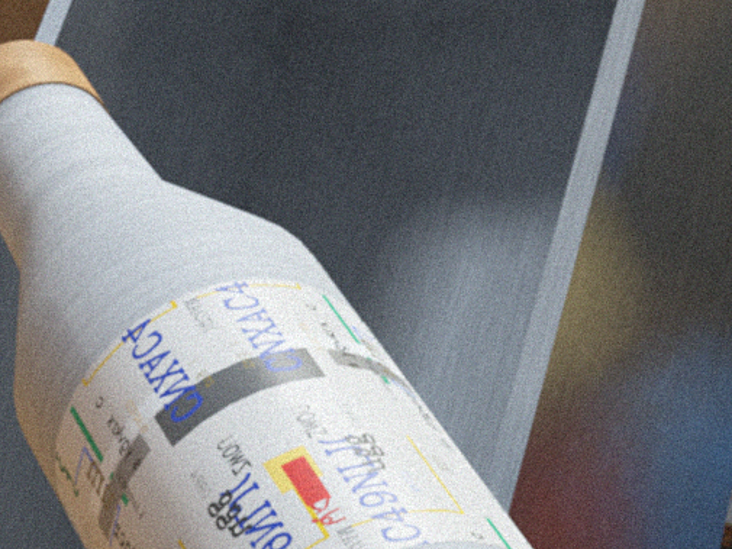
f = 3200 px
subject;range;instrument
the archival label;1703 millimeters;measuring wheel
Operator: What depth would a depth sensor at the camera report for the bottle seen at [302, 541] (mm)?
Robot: 474 millimeters.
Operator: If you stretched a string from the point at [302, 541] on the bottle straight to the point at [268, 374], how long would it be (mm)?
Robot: 40 millimeters.
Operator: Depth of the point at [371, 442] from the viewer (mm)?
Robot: 492 millimeters.
